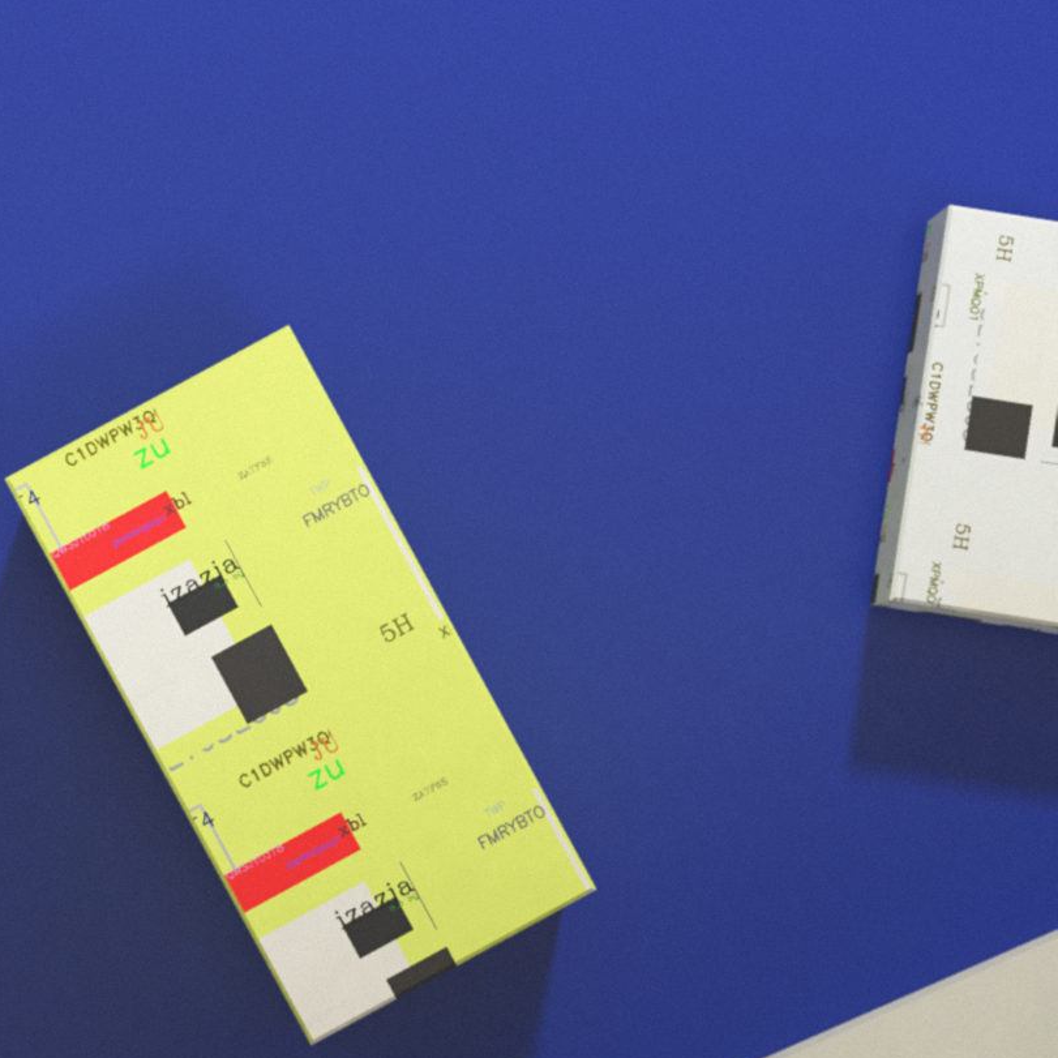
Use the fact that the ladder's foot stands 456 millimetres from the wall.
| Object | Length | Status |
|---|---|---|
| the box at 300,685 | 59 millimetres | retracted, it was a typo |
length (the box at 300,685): 123 millimetres
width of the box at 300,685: 62 millimetres
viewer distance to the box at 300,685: 832 millimetres
